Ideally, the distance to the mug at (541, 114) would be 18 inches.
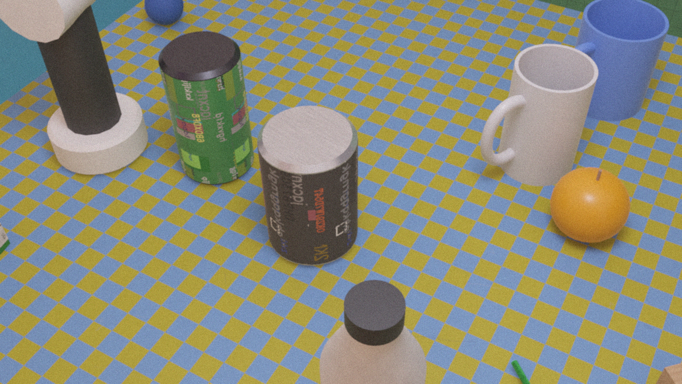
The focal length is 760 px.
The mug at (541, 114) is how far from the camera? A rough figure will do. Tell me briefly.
Around 24 inches.
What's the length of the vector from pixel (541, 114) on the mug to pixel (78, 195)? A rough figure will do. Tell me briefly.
Approximately 16 inches.
